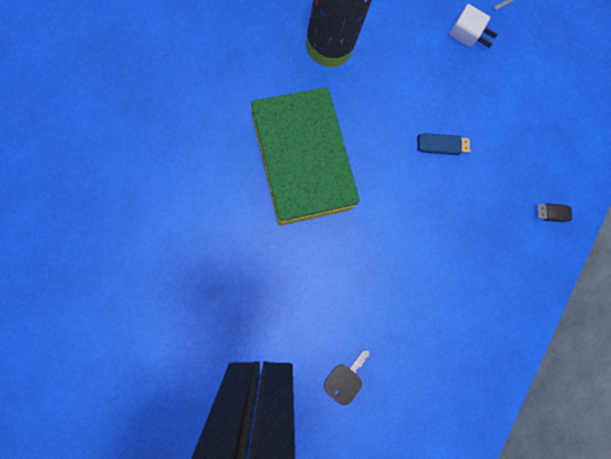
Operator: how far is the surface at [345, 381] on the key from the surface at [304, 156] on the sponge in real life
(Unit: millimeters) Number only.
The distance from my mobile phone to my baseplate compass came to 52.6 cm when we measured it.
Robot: 194
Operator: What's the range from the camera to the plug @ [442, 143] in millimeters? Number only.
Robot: 388
